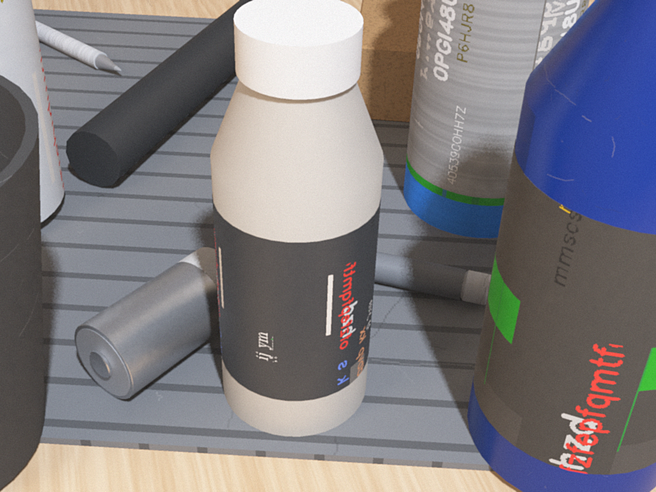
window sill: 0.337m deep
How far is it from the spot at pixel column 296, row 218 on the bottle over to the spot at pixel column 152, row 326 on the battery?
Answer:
0.073m
